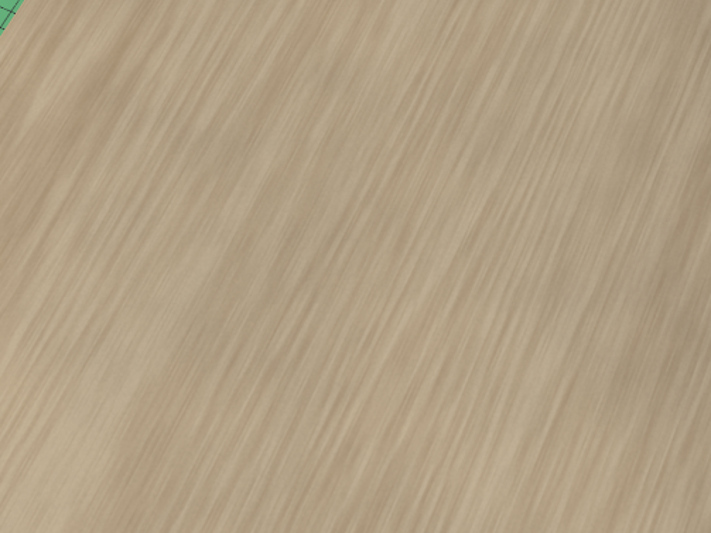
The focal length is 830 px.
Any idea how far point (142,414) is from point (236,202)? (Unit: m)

The Euclidean distance from point (142,414) to point (236,202) measures 0.056 m.

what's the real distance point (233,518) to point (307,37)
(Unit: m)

The Euclidean distance from point (233,518) to point (307,37) measures 0.122 m.

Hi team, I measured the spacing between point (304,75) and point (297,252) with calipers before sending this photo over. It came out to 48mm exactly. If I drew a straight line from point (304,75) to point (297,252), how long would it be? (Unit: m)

The straight-line distance between point (304,75) and point (297,252) is 0.048 m.

